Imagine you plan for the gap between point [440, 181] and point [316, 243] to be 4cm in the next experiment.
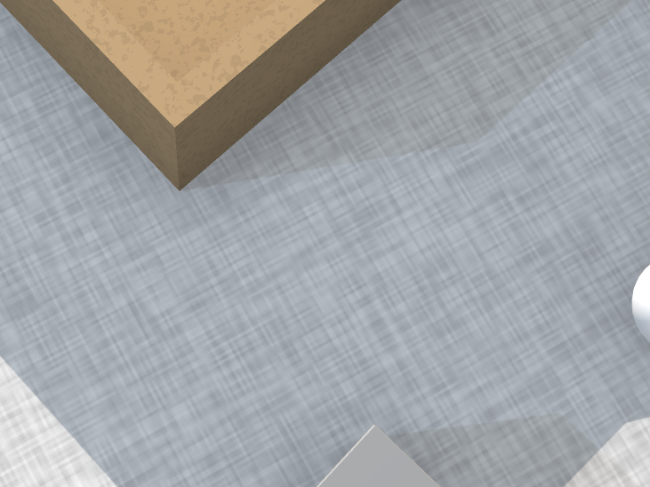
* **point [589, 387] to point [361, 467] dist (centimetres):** 11
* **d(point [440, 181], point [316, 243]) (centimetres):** 6
